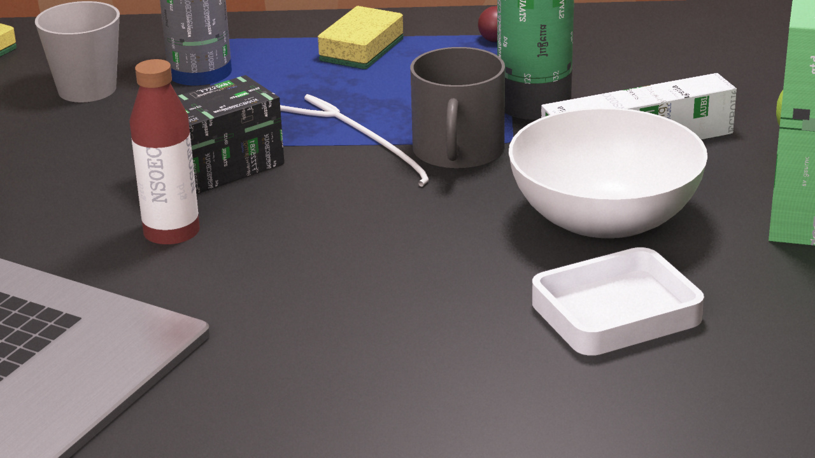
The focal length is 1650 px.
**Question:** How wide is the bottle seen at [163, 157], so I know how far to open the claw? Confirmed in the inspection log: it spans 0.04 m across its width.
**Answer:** 0.04 m

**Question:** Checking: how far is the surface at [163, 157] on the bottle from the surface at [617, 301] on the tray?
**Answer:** 0.33 m

